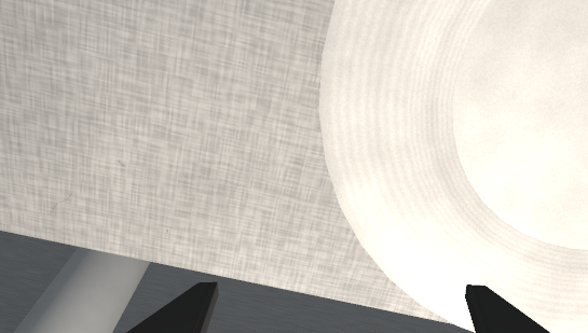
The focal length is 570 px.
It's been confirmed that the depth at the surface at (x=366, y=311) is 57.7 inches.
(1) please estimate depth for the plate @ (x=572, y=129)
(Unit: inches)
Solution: 9.4 inches
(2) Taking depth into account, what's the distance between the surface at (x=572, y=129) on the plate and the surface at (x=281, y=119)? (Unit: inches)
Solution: 5 inches
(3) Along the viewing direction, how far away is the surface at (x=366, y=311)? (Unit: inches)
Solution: 57.7 inches
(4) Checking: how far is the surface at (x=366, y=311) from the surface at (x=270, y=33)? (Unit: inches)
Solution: 51.9 inches
